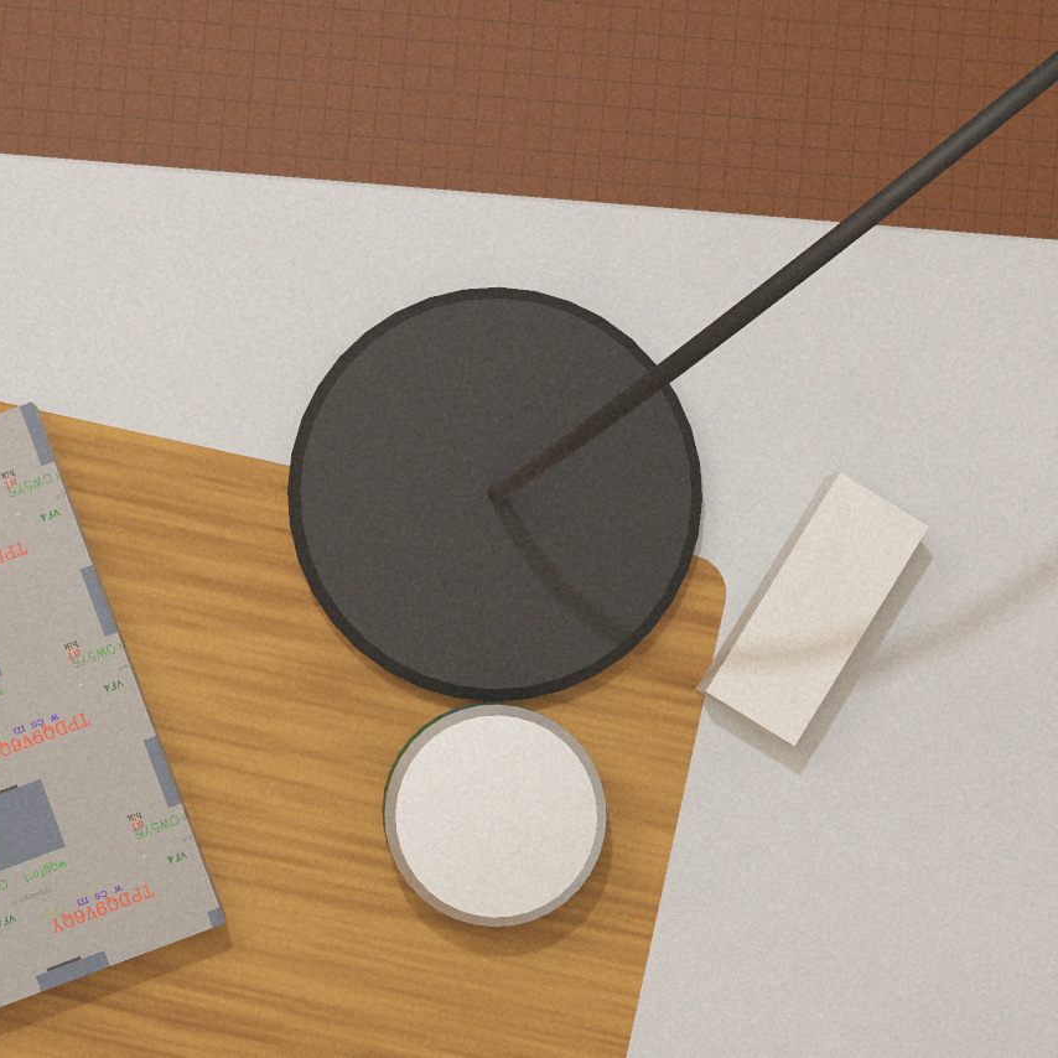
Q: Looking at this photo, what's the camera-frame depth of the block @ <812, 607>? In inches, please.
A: 45.6 inches
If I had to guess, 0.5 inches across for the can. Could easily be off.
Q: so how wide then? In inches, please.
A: 3.4 inches
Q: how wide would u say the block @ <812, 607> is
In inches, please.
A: 1.7 inches
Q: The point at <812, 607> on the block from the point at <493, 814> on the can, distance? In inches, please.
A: 5.8 inches
